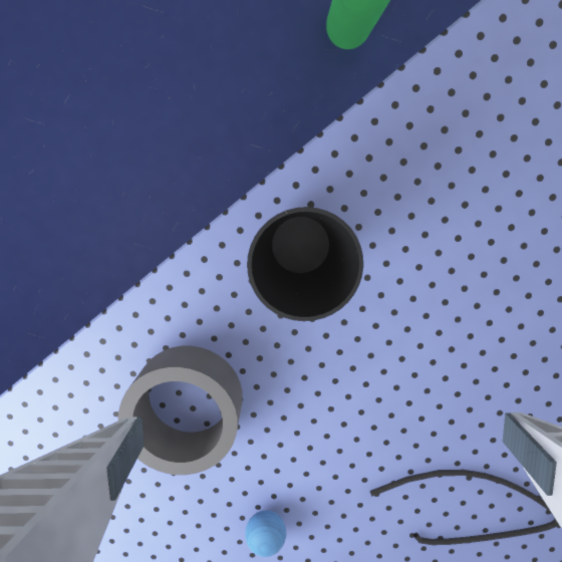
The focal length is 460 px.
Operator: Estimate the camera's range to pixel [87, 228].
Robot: 1.024 meters
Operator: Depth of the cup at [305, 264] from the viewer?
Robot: 0.399 meters
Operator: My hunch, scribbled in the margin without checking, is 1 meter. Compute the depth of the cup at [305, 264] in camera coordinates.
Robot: 0.399 meters
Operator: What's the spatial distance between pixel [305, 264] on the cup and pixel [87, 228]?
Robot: 0.778 meters
